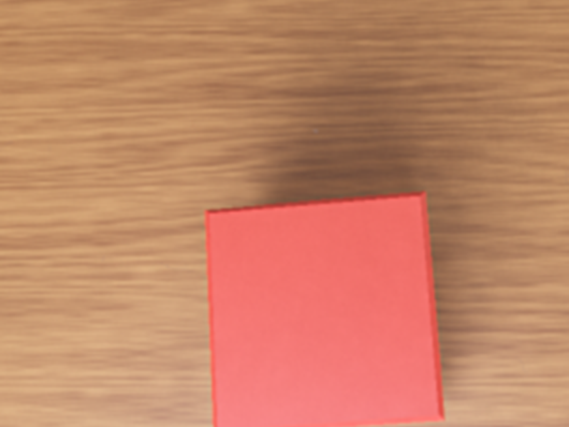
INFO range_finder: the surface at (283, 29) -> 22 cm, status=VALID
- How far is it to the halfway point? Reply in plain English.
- It works out to 11 cm.
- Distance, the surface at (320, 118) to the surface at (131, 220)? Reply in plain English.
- As the crow flies, the surface at (320, 118) to the surface at (131, 220) is 5.6 cm.
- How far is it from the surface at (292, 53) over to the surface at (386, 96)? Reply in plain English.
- The distance from the surface at (292, 53) to the surface at (386, 96) is 2.8 cm.
